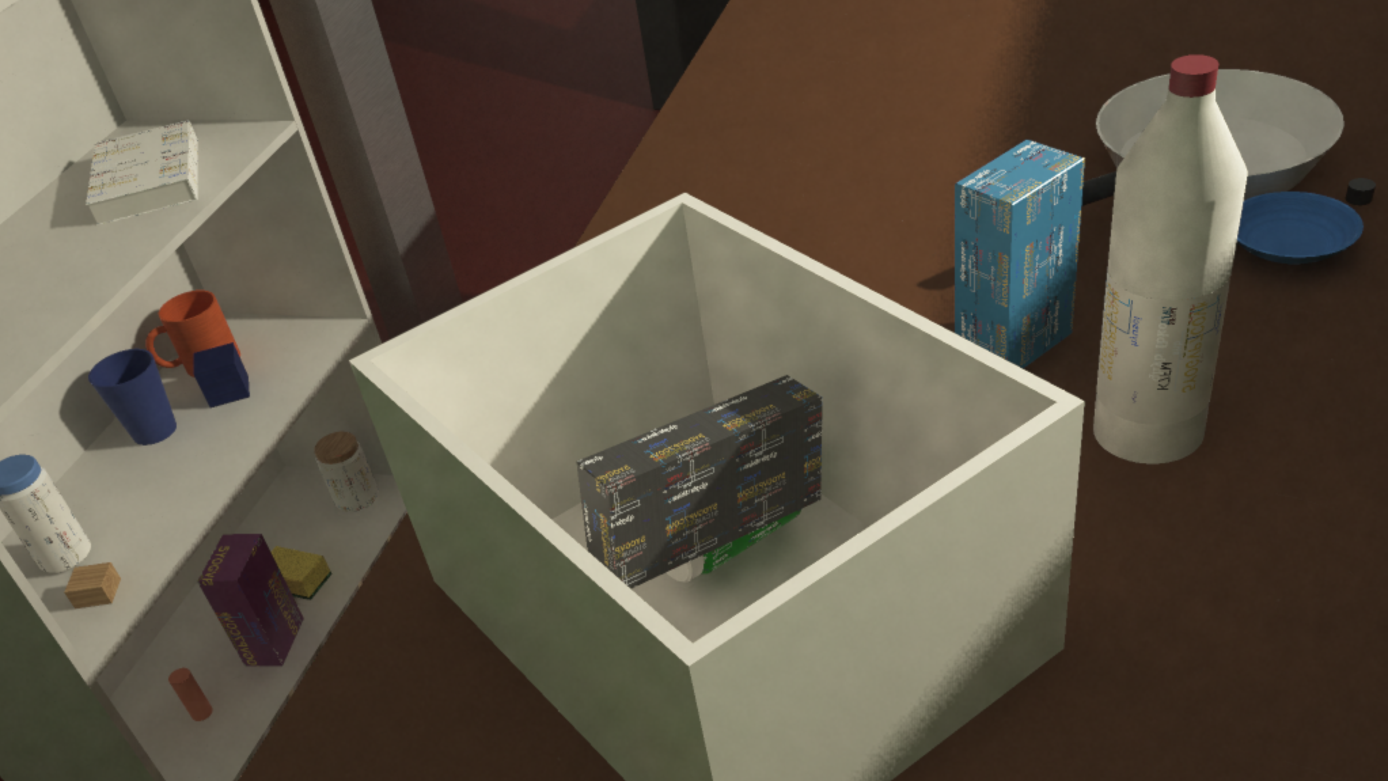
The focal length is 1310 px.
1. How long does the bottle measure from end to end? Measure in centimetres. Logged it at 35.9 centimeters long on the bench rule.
35.9
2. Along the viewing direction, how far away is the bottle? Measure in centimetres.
107.7
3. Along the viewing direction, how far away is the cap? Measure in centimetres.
146.4
